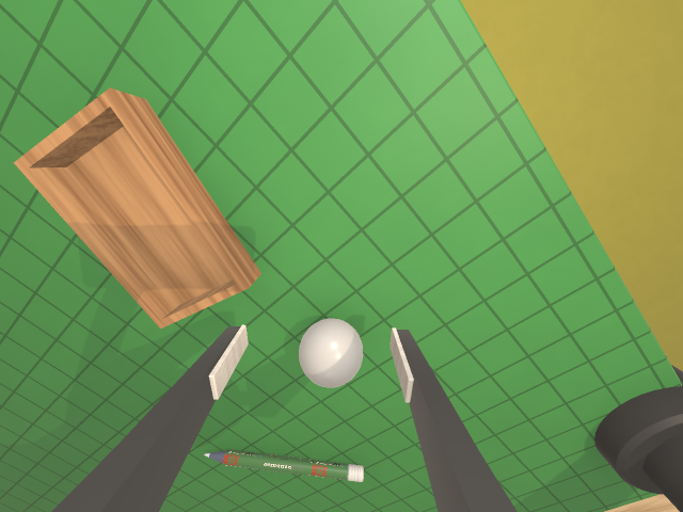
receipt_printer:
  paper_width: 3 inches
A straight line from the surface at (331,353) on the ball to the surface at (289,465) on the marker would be 6.3 inches long.
